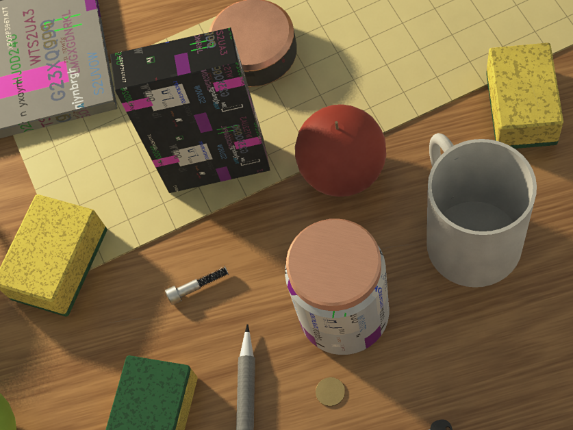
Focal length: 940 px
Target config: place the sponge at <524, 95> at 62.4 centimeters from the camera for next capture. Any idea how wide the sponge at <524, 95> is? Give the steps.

Distance: about 86.7 cm
Edge pixels: (490, 100), (558, 91)
Size in the image = sqrt((558 - 490)^2 + (100 - 91)^2) = 69 px
Actual size = distance * size in the image / focal length = 86.7 * 69 / 940 = 6.4 cm
